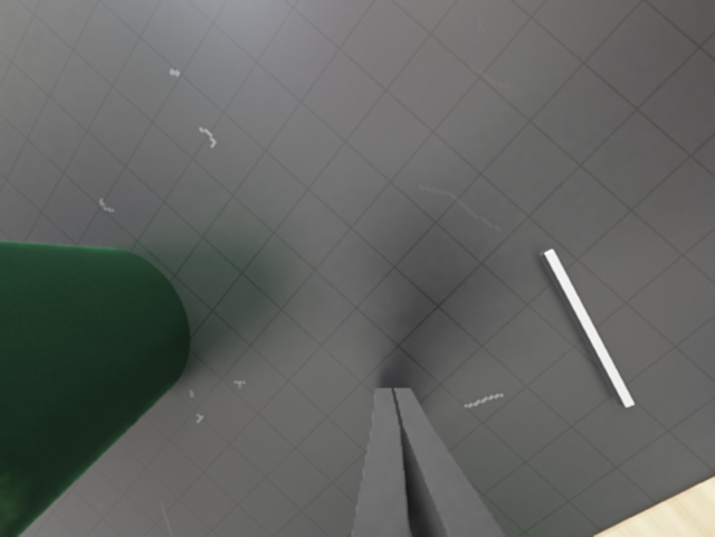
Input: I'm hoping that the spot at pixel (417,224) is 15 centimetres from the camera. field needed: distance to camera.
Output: 8.7 centimetres
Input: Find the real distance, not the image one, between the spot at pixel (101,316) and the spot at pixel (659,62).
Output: 14.5 centimetres
